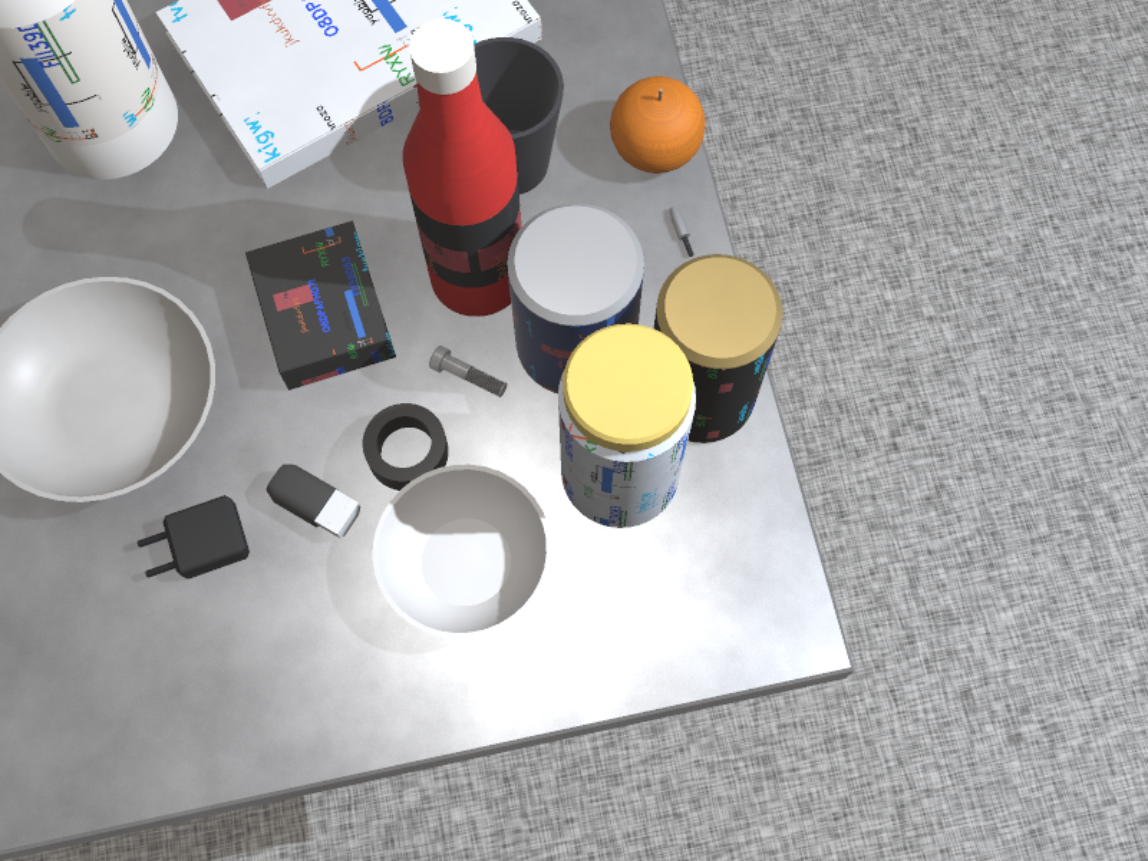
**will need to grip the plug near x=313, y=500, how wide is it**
Roughly 2.5 centimeters

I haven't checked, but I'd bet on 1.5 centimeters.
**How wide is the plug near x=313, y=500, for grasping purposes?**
Roughly 2.5 centimeters

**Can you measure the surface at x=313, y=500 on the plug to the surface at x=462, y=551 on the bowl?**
Roughly 9.1 centimeters

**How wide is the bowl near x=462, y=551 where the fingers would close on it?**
Roughly 9.9 centimeters

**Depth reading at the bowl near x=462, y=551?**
Roughly 76.3 centimeters

